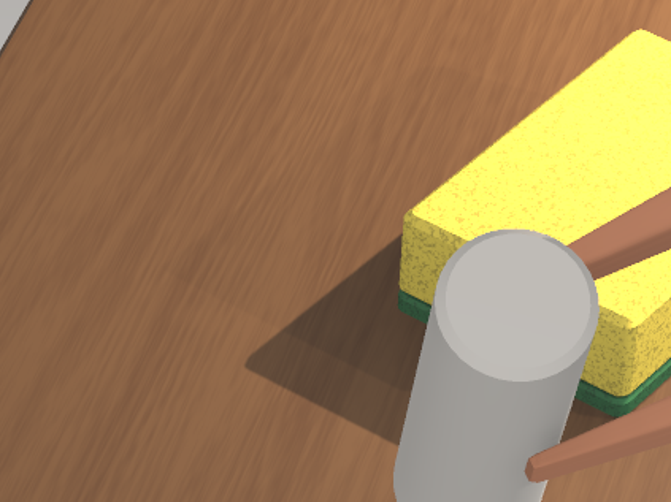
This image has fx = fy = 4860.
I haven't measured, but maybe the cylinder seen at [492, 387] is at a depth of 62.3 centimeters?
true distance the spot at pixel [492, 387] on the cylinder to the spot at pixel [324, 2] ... 66.3 centimeters
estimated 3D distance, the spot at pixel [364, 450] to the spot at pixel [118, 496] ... 6.4 centimeters
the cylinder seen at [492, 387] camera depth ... 72 centimeters
